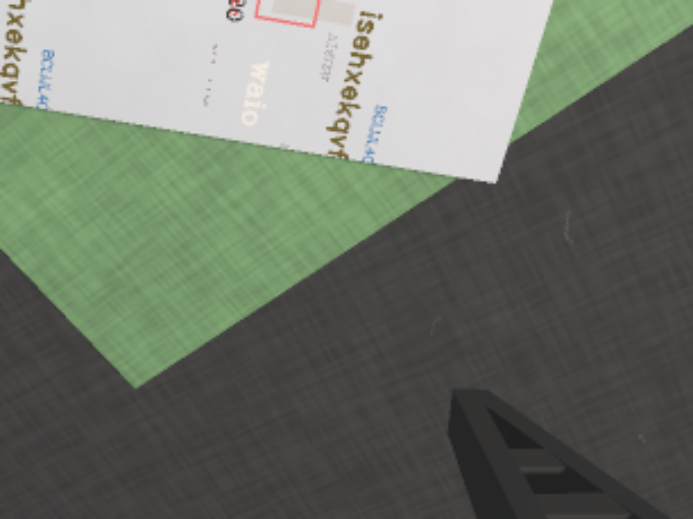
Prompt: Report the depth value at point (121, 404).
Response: Around 13.7 inches.

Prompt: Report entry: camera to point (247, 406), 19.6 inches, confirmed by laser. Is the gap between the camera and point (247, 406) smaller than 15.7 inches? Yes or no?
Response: No.

